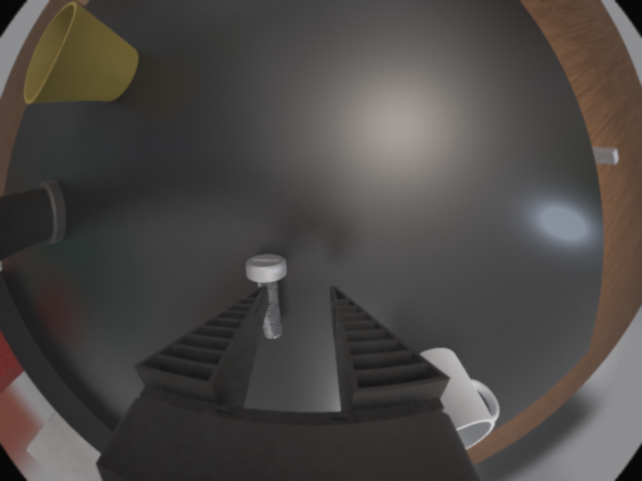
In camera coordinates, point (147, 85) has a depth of 6 inches.
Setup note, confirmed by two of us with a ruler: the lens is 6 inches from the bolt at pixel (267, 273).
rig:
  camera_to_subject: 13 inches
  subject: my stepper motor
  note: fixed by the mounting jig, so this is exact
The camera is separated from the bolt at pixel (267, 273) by 6 inches.
